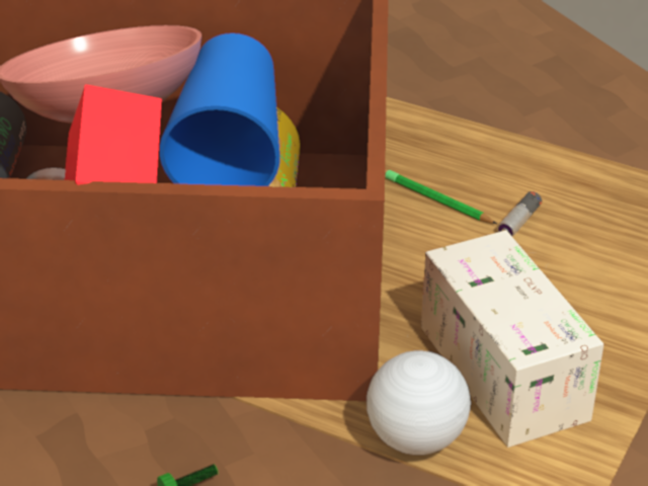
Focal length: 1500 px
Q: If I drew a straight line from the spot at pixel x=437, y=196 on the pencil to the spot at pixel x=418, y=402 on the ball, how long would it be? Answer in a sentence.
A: A string stretched from the spot at pixel x=437, y=196 on the pencil to the spot at pixel x=418, y=402 on the ball would measure 11.5 in.
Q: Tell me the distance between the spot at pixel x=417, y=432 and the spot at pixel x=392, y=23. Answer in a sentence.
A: The segment joining the spot at pixel x=417, y=432 and the spot at pixel x=392, y=23 has a length of 23 in.
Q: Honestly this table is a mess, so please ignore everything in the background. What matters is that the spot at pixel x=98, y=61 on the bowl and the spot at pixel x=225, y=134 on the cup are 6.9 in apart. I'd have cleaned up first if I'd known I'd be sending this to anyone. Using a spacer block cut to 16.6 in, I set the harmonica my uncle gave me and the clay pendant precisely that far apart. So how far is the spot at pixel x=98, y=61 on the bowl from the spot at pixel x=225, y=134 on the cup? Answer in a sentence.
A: Taking depth into account, the spot at pixel x=98, y=61 on the bowl and the spot at pixel x=225, y=134 on the cup are 6.9 in apart.
